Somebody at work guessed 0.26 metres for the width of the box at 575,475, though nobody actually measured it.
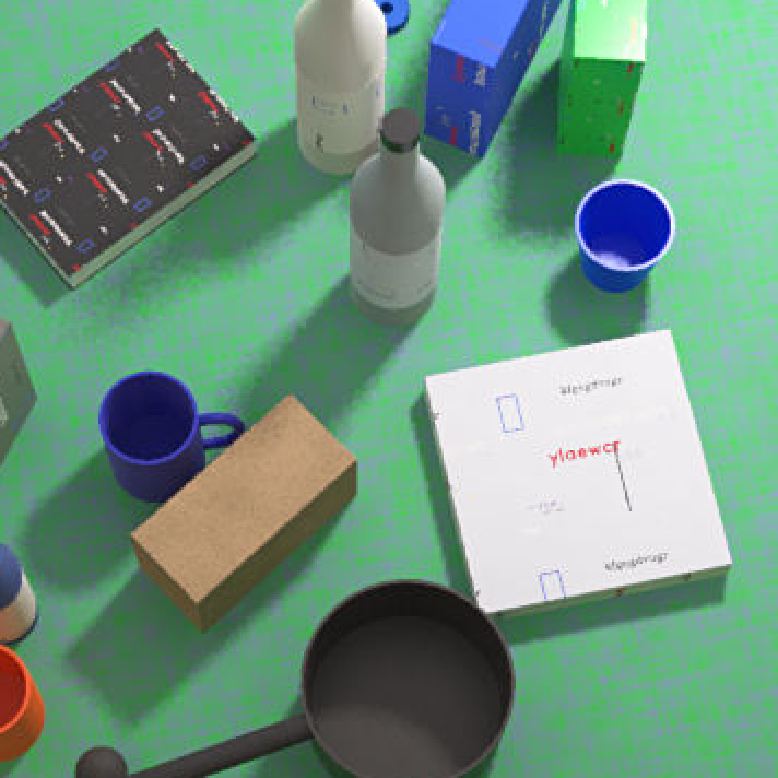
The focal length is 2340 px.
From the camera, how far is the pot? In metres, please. 1.93 metres
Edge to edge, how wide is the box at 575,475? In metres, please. 0.21 metres
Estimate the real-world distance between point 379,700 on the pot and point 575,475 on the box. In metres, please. 0.25 metres
